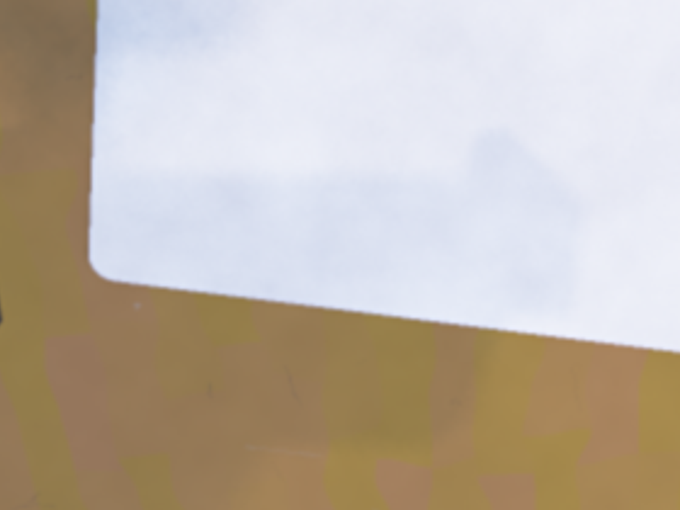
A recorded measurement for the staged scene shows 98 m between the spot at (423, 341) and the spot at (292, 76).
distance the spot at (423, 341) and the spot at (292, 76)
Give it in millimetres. I think there's been a mix-up: it looks like 98 millimetres, not 98 m.
